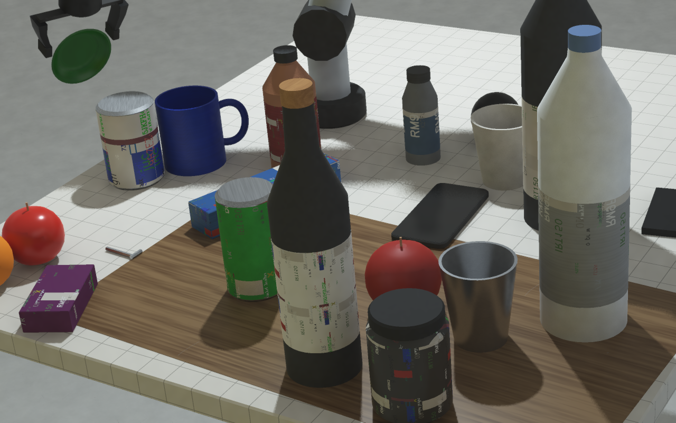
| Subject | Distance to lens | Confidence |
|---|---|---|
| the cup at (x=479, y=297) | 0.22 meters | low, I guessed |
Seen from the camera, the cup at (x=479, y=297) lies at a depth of 1.3 meters.
